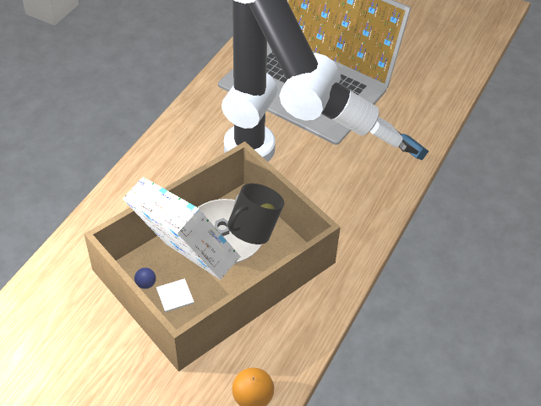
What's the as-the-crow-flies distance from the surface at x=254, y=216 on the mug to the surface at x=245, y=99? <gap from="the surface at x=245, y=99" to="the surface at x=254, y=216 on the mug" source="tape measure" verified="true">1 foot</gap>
I get 1 foot.
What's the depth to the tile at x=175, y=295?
It's 6.1 feet away.
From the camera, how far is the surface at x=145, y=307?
That's 5.6 feet.
